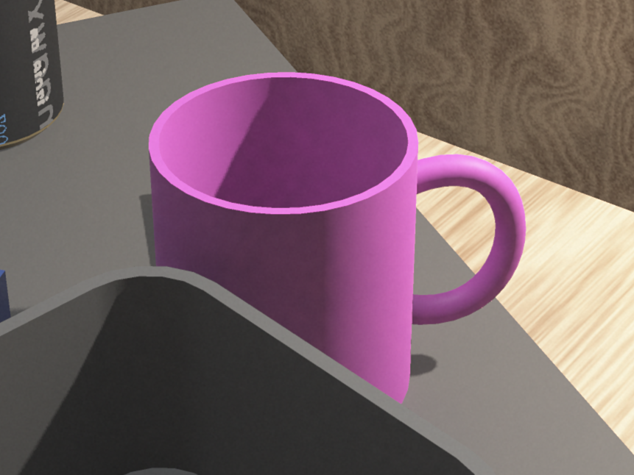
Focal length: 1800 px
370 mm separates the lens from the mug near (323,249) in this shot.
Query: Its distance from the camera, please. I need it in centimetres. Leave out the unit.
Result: 37
